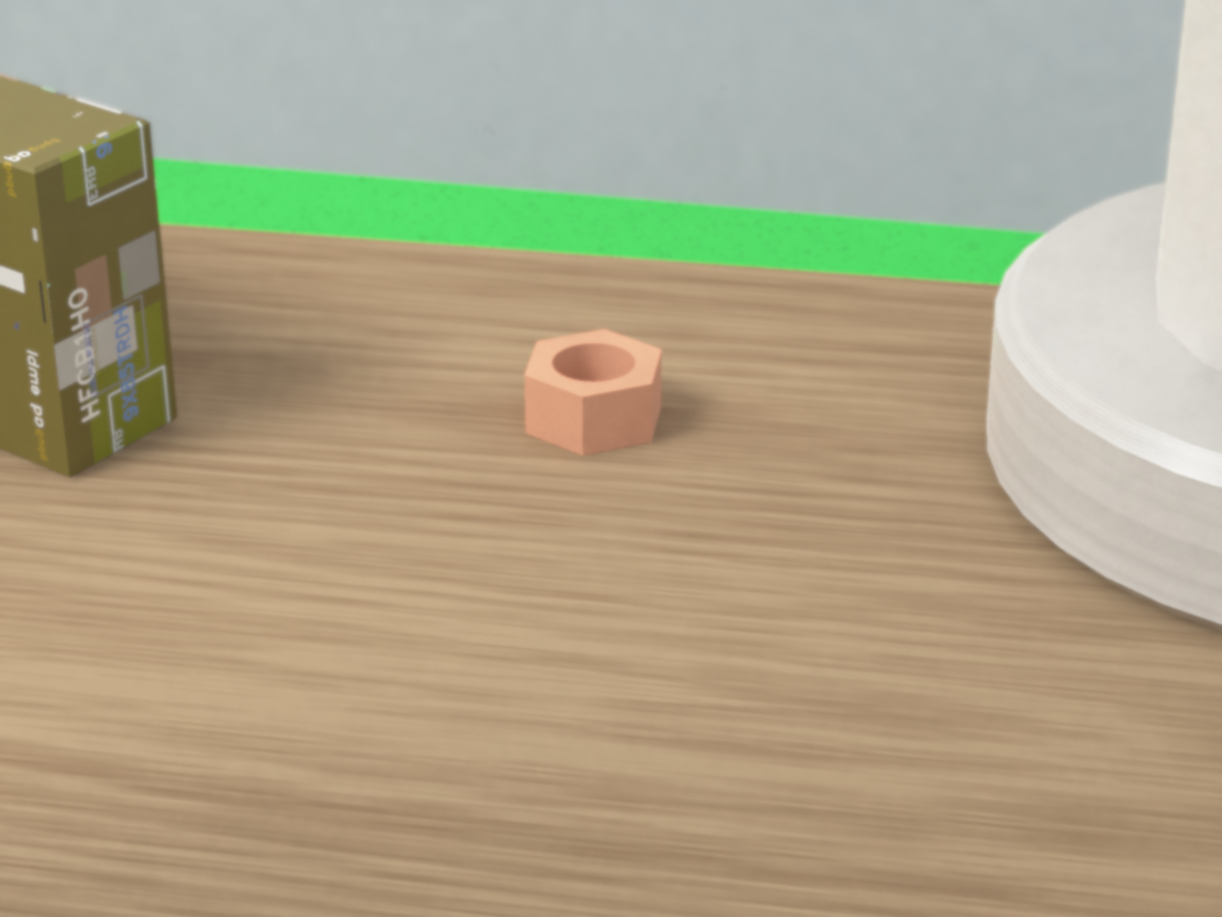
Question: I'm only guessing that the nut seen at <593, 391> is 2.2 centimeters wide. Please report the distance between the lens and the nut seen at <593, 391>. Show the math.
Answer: Real size ≈ 2.7 cm
Edge pixels: (525, 392), (660, 392)
Size in the image = 660 - 525 = 135 px
Focal length ≈ 2730 px
Distance from the camera = focal length × real size / size in the image = 2730 × 2.7 / 135 = 54.6 cm
